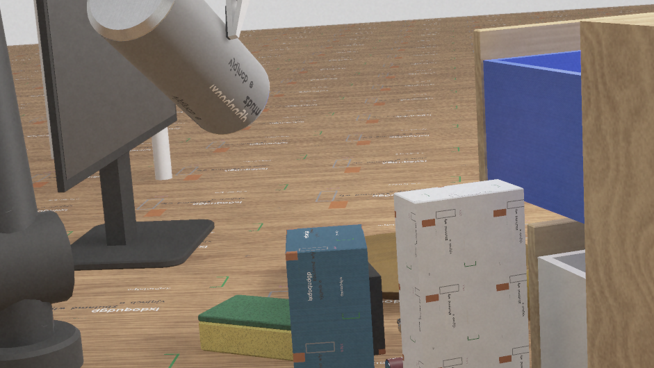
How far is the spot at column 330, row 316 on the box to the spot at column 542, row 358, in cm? I get 16.9 cm.
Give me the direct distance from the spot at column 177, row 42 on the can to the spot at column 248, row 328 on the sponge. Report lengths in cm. About 51.6 cm apart.
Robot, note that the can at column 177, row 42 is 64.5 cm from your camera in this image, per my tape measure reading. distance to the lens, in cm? 64.5 cm, going by the figure you gave.
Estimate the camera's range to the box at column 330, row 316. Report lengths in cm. 97.7 cm.
